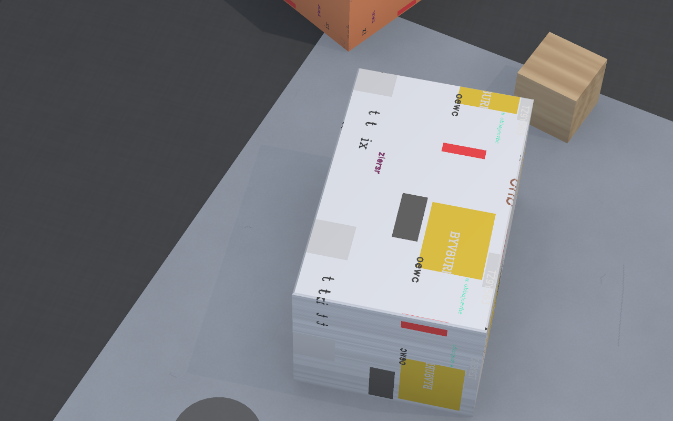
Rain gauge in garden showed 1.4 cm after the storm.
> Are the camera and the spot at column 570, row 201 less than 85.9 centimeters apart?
Yes
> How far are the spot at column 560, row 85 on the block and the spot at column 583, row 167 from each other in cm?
~4.1 centimeters
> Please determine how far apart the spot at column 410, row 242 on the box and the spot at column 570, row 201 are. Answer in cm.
~12.6 centimeters
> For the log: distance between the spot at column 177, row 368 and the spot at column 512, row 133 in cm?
~17.3 centimeters
